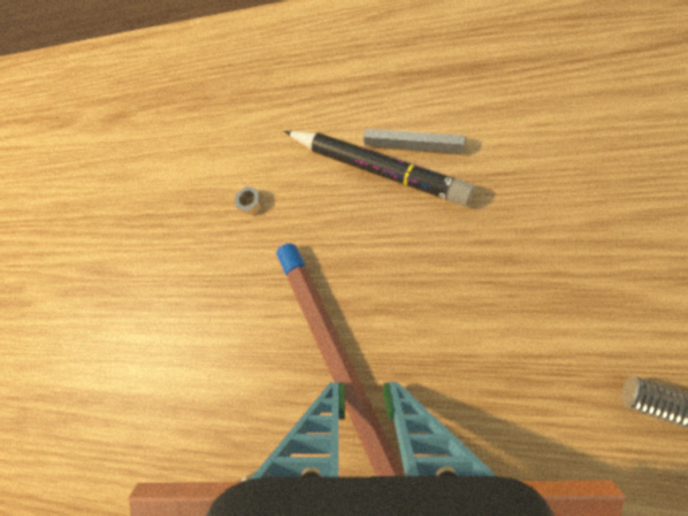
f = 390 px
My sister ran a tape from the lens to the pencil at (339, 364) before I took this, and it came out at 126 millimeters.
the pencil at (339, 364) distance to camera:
126 millimeters
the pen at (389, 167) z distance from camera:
141 millimeters
